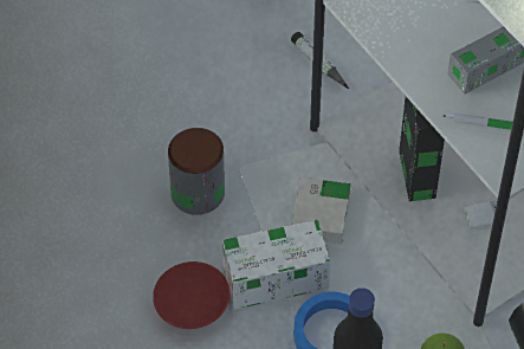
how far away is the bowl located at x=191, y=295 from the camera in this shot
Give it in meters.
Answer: roughly 2.17 metres
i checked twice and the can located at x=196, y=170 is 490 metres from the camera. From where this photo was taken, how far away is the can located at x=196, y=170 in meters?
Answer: Roughly 2.17 metres. The 490 metres figure must have the wrong number or unit.
